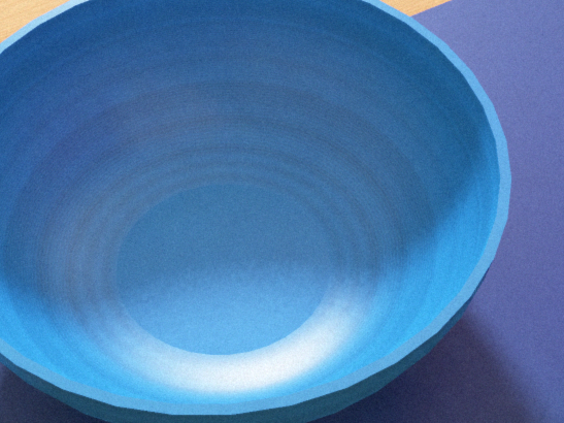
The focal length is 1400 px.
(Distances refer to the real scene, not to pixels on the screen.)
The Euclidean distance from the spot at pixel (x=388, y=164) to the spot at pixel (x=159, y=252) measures 75 mm.
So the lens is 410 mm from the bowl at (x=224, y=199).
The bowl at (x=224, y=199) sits 410 mm from the camera.
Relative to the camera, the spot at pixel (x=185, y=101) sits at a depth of 421 mm.
